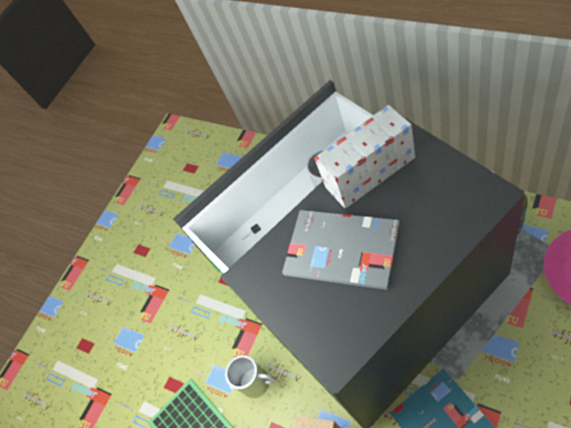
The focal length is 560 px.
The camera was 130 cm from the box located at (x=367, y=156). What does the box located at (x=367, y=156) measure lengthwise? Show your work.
Depth = 130.0 cm, as given
Endpoints: (325, 186), (409, 124)
Apparent span = √((409 - 325)² + (186 - 124)²) = 104 px
True span = depth · apparent span / focal length = 130.0 · 104 / 560 = 24.1 cm
